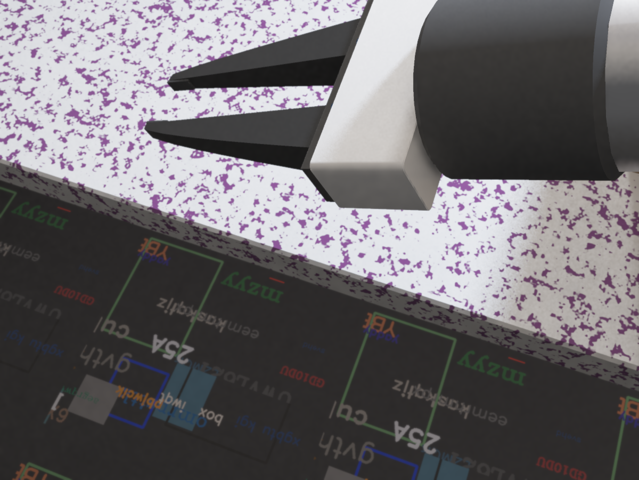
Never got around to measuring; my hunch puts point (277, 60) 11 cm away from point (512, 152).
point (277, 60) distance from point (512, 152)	13 cm
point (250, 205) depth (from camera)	46 cm
